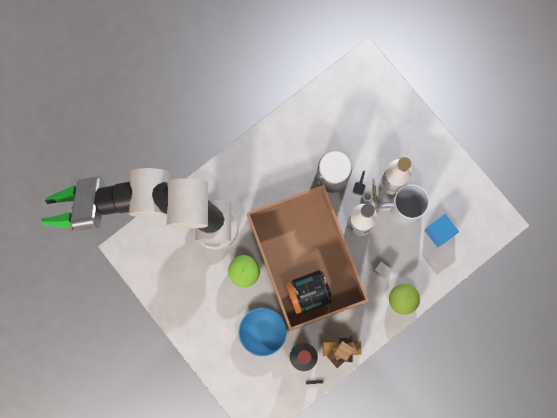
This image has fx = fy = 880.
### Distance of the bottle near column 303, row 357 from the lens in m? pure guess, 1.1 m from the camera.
1.9 m.

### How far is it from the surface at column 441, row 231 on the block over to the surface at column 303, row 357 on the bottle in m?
0.5 m.

